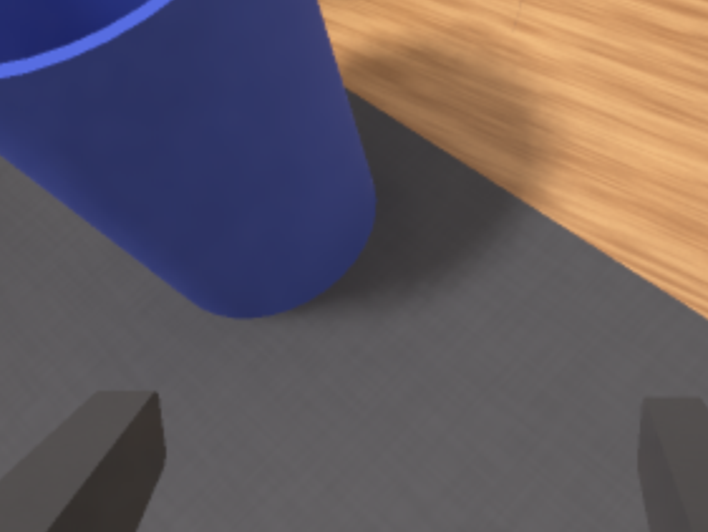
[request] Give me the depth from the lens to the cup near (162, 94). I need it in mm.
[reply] 164
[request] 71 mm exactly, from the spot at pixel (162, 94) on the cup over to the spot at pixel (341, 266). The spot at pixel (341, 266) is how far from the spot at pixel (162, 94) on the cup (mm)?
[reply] 71
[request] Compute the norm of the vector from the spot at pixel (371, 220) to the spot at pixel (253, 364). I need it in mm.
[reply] 41
